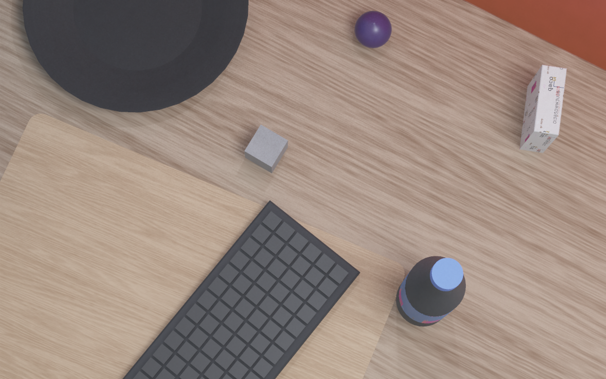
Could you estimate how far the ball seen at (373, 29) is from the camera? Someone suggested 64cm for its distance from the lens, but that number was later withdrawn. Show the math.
True size ≈ 4.2 cm
Edges: (359, 42), (386, 16)
Size in the image = sqrt((386 - 359)^2 + (42 - 16)^2) = 37 px
Focal length ≈ 1340 px
Depth = focal length * true size / size in the image = 1340 * 4.2 / 37 = 152.1 cm
